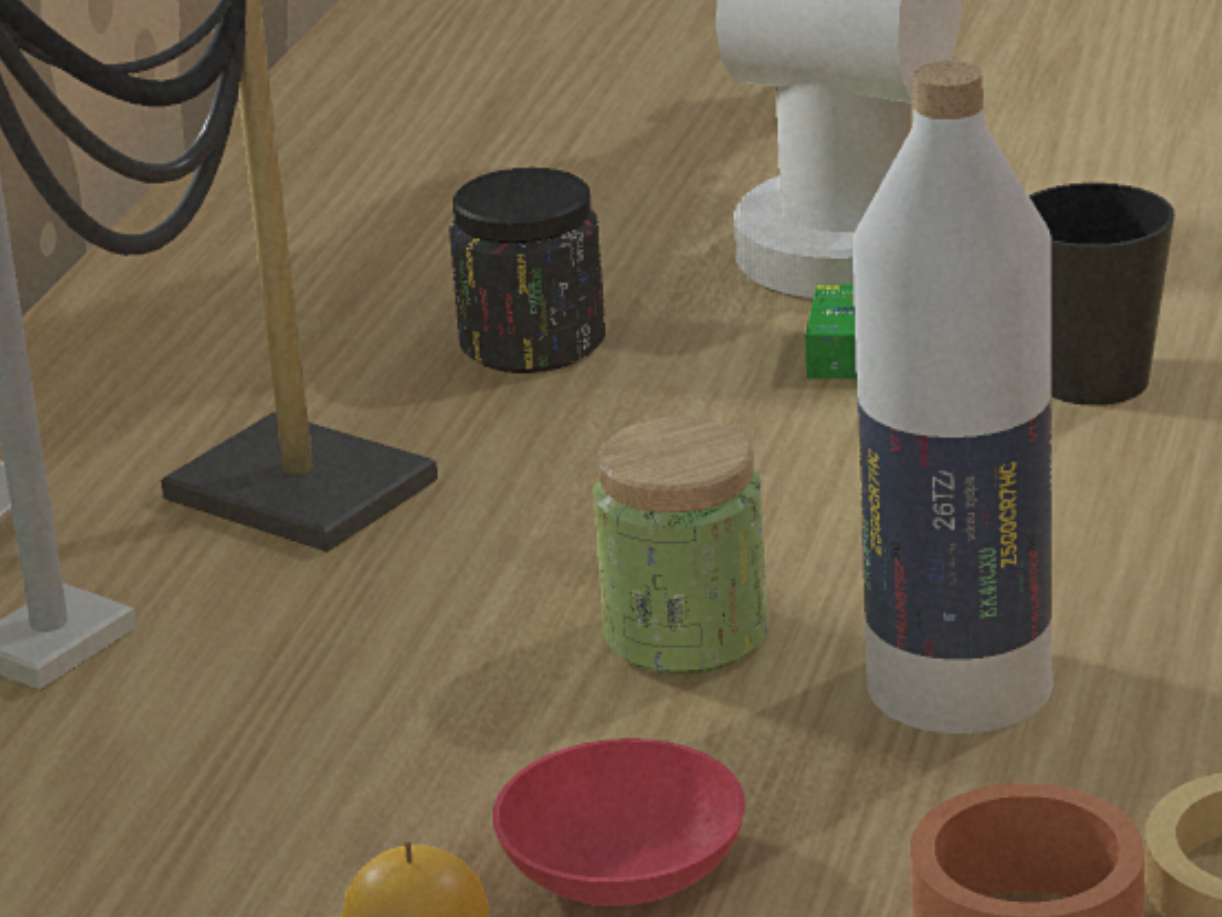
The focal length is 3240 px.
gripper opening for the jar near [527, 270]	0.09 meters
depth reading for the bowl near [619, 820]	1.45 meters
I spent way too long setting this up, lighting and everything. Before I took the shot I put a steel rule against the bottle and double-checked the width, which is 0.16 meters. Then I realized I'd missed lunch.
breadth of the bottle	0.16 meters
